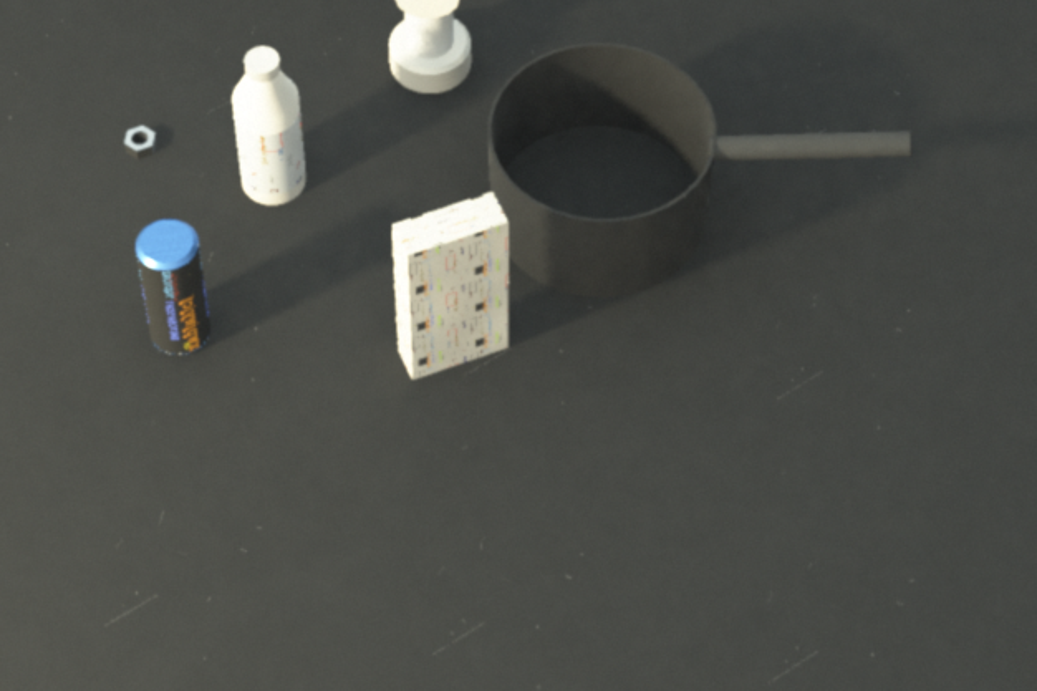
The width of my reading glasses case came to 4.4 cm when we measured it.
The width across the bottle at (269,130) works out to 6 cm.
